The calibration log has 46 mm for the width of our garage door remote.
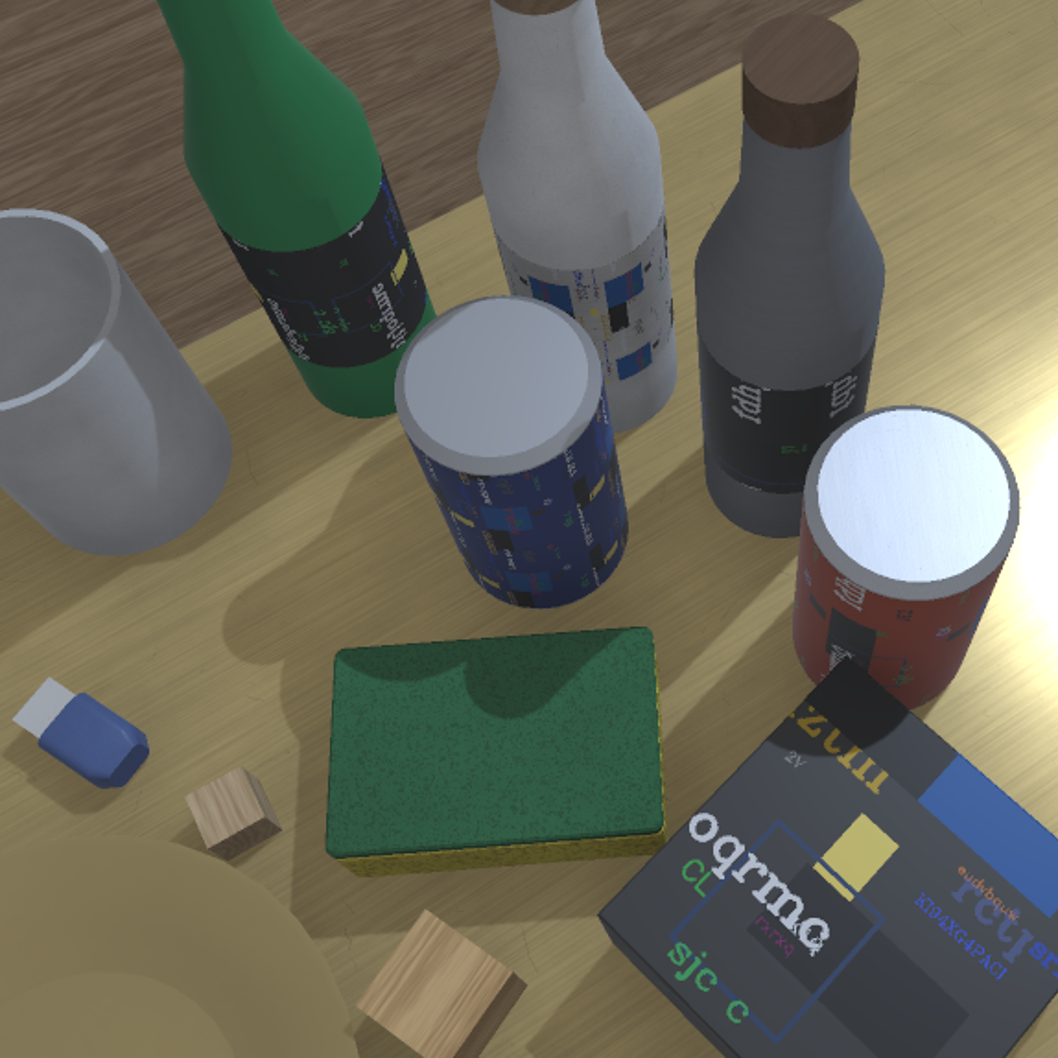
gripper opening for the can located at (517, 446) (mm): 63
